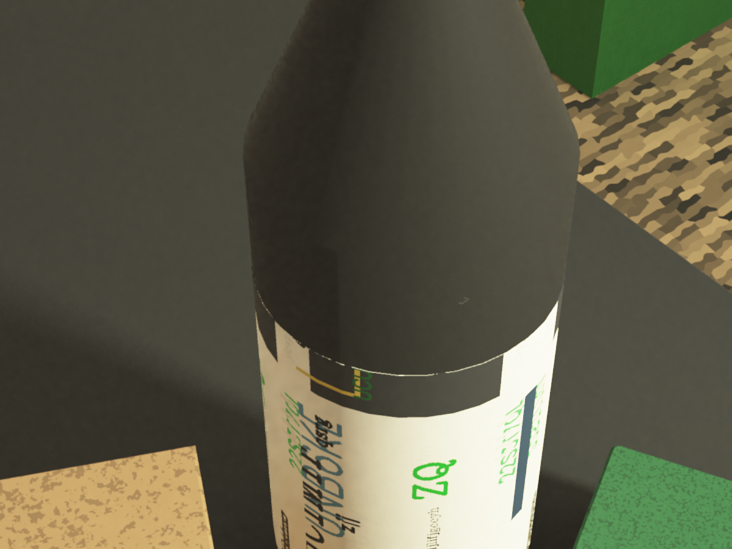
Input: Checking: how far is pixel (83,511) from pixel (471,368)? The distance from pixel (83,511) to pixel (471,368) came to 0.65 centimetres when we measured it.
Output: About 10.7 centimetres, going by the photo. Is 0.65 centimetres a typo?
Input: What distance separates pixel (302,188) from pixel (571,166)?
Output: About 6 centimetres
